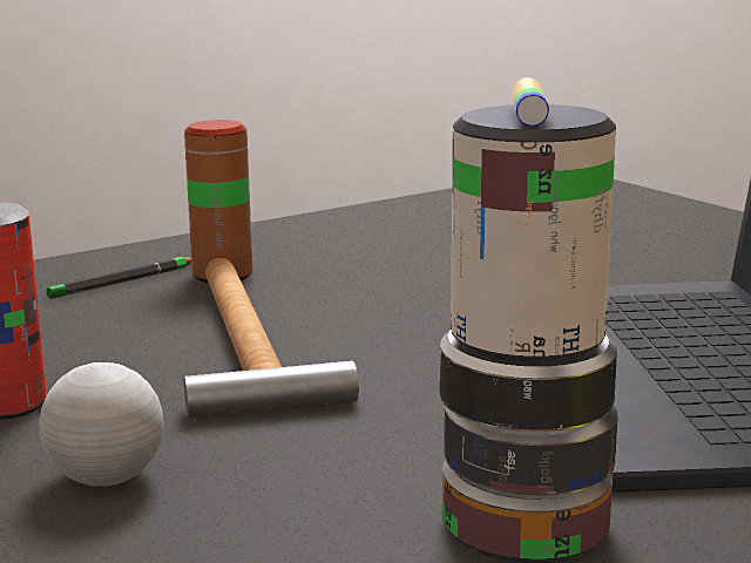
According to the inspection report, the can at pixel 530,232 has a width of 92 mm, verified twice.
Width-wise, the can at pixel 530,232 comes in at 92 mm.
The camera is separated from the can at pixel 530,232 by 711 mm.
